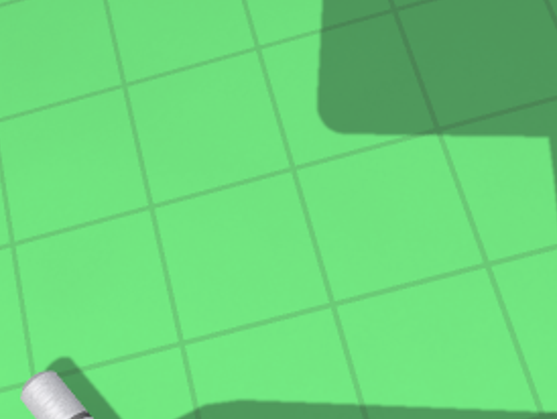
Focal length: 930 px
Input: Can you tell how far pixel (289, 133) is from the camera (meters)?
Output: 0.155 m.
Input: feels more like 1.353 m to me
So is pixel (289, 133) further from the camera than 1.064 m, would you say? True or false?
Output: False.
